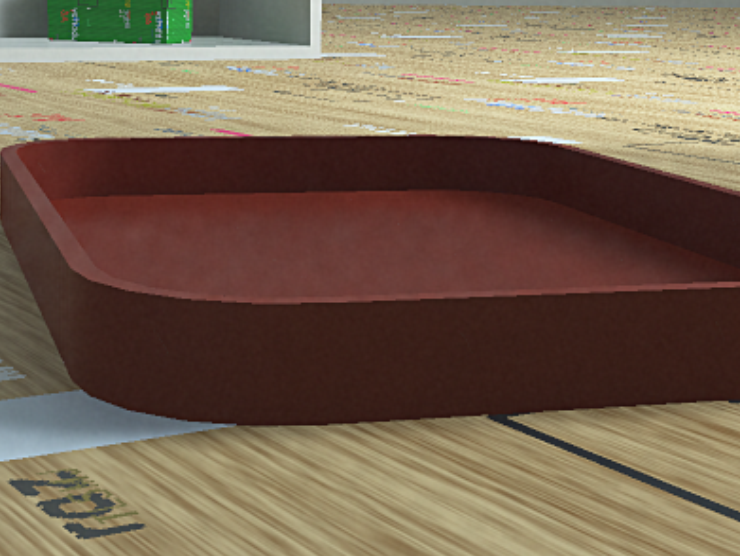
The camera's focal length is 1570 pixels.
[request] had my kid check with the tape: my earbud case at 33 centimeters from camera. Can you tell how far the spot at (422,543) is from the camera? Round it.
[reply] ~25 centimeters.
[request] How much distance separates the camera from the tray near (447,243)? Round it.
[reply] ~50 centimeters.
